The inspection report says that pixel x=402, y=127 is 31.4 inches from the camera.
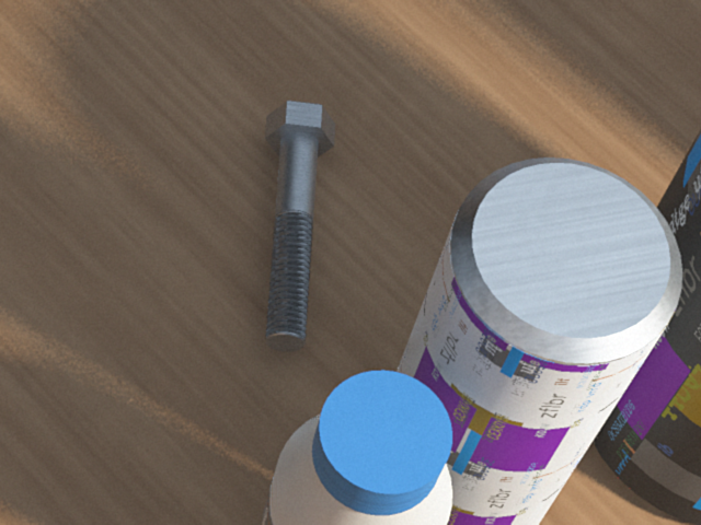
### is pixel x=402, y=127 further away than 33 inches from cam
no

